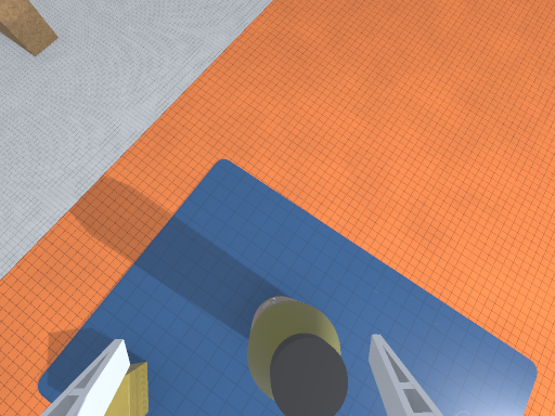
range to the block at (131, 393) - 9 inches.
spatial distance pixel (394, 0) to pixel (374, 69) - 5 inches.
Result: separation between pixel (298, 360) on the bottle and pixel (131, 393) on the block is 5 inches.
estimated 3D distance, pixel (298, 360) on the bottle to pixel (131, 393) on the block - 5 inches.
